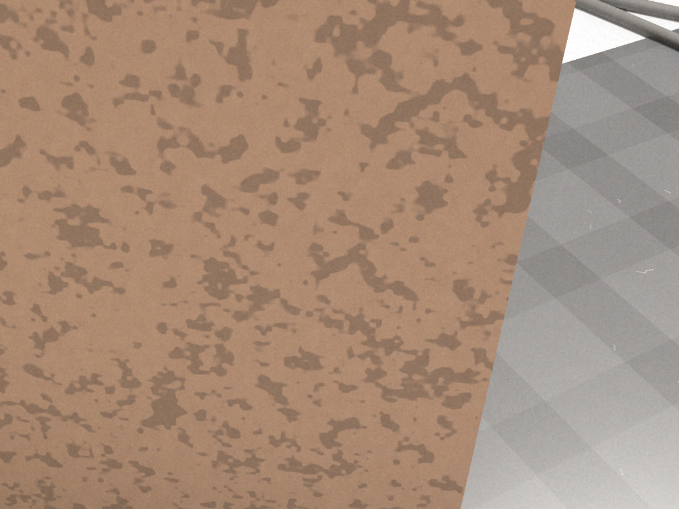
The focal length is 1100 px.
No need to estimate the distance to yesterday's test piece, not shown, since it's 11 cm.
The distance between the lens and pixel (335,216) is 15.1 cm.
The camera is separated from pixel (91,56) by 13.7 cm.
